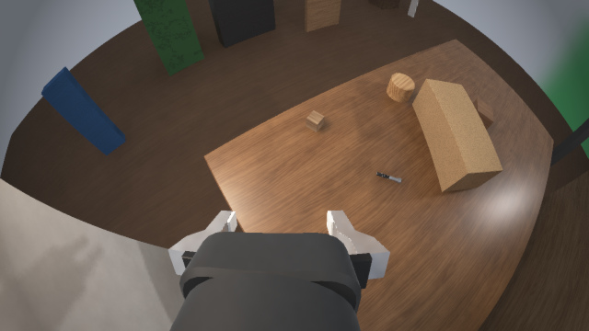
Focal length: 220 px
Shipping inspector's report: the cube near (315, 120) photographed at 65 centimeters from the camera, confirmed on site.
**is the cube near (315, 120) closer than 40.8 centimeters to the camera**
No

